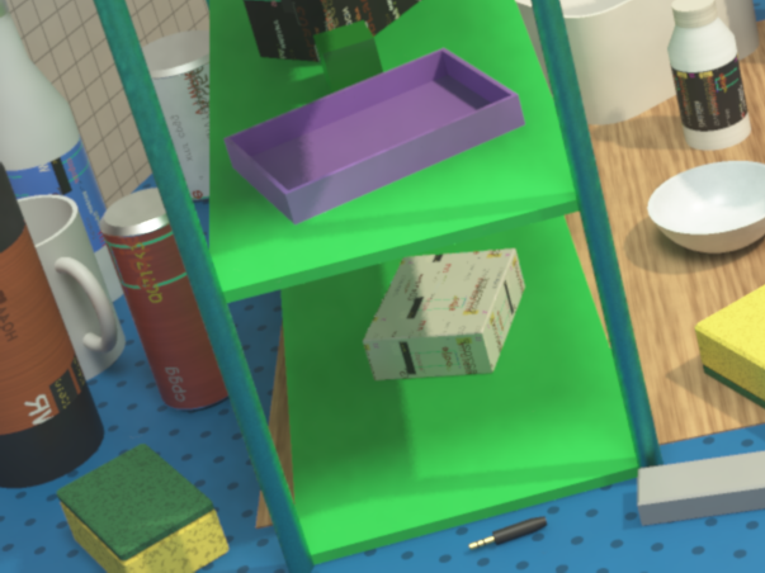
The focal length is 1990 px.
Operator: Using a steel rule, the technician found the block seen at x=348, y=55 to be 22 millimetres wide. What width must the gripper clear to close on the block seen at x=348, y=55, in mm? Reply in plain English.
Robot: 22 millimetres
